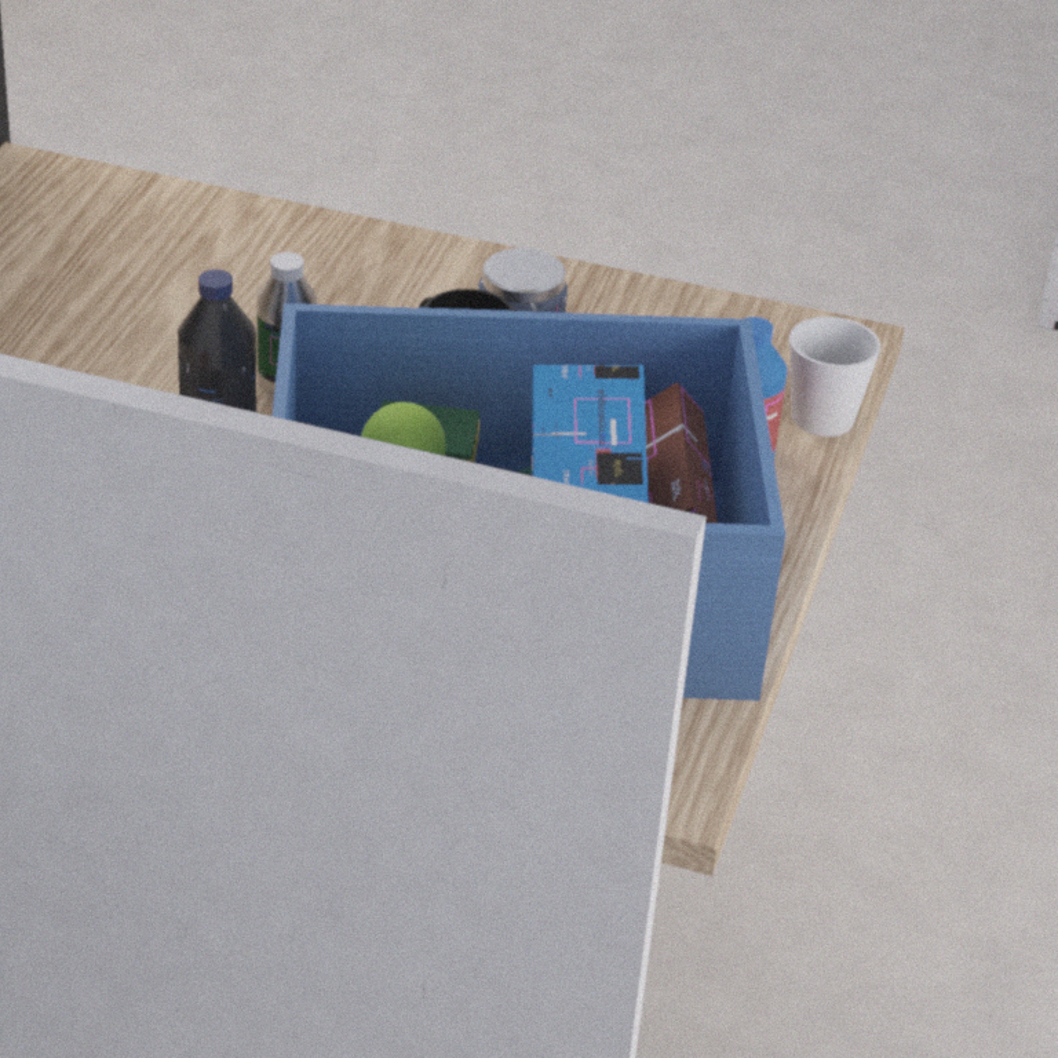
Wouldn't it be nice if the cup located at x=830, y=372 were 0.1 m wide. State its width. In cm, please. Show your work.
Depth ≈ 226.0 cm
Opposite edges: (791, 376), (869, 376)
Size in pixels = 869 - 791 = 78 px
Focal length ≈ 2500 px
Real size = depth · size in pixels / focal length = 226.0 · 78 / 2500 = 7.1 cm
